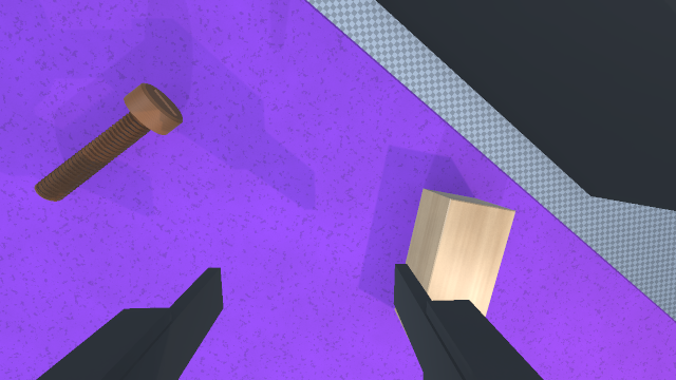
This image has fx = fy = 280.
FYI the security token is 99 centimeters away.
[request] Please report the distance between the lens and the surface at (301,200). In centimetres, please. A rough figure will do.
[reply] 21 centimeters
